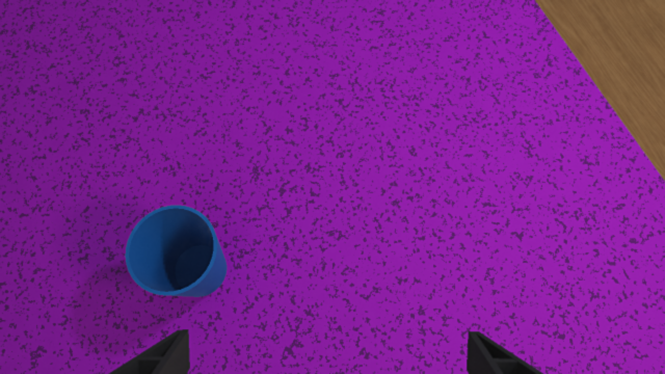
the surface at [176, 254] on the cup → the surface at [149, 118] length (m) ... 0.164
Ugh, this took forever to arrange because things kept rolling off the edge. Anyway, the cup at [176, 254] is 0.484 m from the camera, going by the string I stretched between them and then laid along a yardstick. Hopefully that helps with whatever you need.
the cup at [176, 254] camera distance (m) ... 0.484
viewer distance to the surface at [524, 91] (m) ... 0.545
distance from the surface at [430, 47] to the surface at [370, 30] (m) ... 0.067
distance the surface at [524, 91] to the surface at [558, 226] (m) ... 0.144
